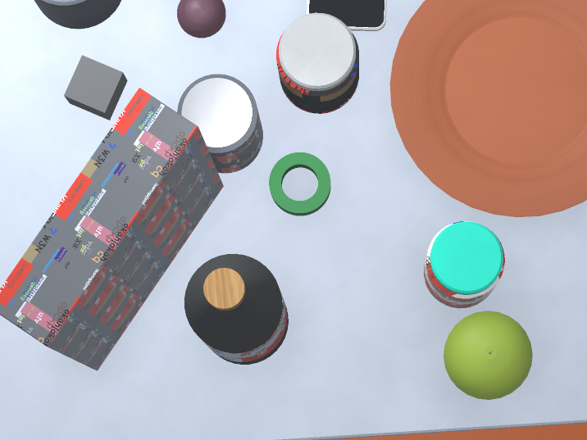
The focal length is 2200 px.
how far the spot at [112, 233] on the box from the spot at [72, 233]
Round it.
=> approximately 3 cm
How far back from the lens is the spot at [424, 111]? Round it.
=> approximately 191 cm
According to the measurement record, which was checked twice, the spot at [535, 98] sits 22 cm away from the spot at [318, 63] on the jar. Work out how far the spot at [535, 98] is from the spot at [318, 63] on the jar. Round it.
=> 22 cm
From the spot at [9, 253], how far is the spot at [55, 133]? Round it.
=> approximately 11 cm
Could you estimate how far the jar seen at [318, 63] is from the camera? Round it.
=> approximately 184 cm
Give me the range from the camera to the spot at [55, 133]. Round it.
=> approximately 196 cm
